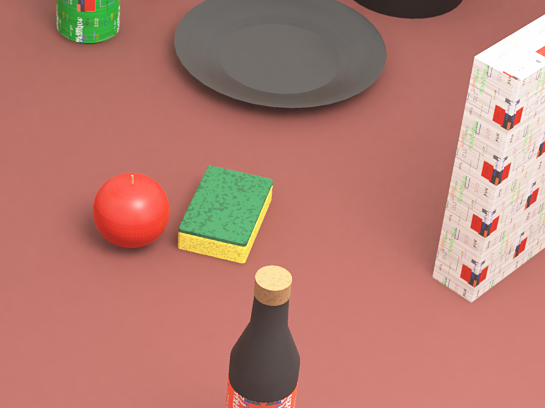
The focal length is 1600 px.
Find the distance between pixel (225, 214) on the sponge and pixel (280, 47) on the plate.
0.36 m.
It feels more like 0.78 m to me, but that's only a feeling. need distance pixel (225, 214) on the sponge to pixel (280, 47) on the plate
0.36 m.
